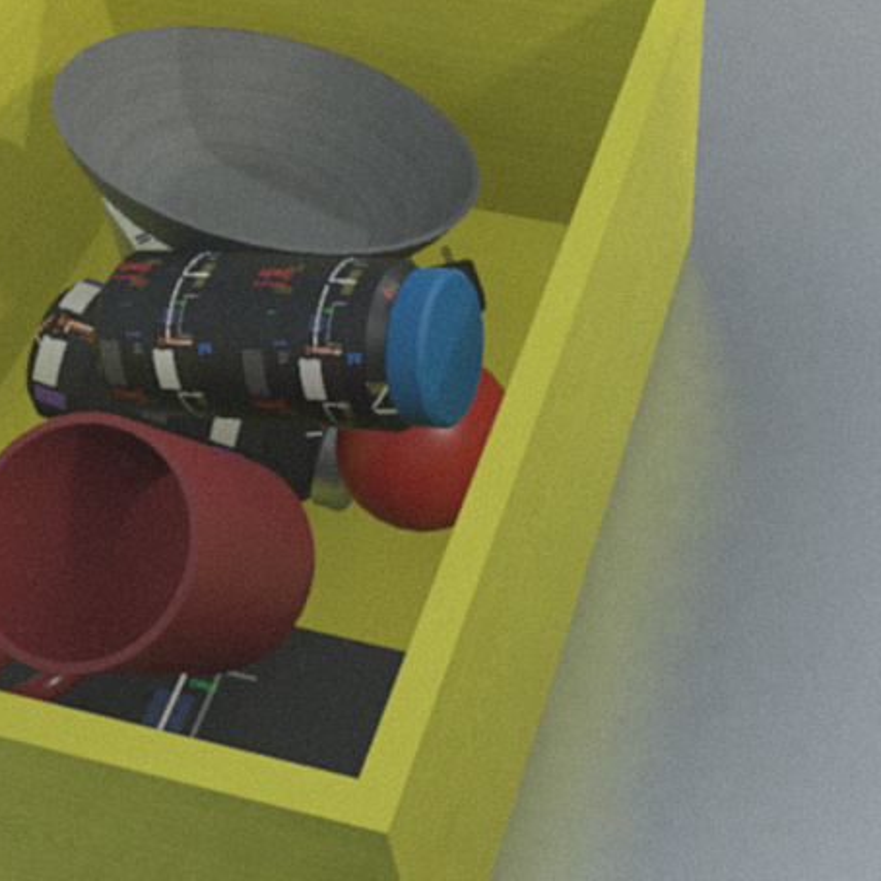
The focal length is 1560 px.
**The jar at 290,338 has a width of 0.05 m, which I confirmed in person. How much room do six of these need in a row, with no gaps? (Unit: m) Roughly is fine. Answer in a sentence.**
It works out to 0.3 m.

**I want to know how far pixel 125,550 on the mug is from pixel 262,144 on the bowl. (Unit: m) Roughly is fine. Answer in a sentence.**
The direct distance between pixel 125,550 on the mug and pixel 262,144 on the bowl works out to 0.2 m.

